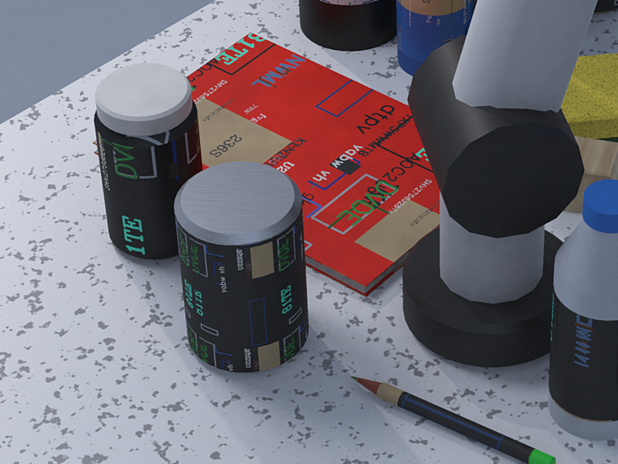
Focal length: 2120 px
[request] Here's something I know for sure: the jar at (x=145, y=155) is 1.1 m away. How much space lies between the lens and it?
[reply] 1.1 m
